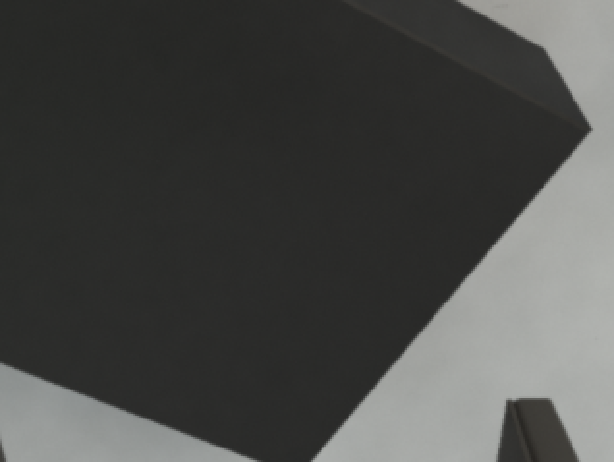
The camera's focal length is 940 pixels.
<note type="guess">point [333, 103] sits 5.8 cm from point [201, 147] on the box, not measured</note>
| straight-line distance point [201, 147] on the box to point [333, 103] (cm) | 3.2 |
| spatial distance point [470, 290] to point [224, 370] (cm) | 9 |
